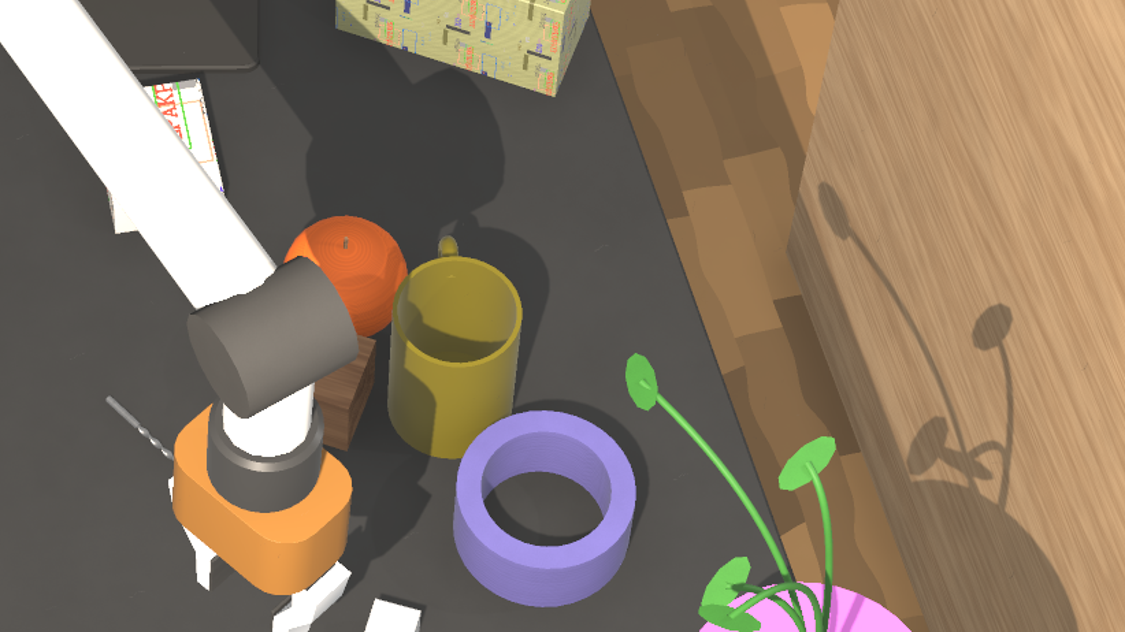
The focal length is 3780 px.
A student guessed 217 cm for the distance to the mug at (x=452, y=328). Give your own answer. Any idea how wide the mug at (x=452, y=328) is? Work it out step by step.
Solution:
Distance: about 218.6 cm
Endpoints: (391, 342), (517, 353)
Span in the image = sqrt((517 - 391)^2 + (353 - 342)^2) = 126 px
True span = distance * span in the image / focal length = 218.6 * 126 / 3780 = 7.3 cm
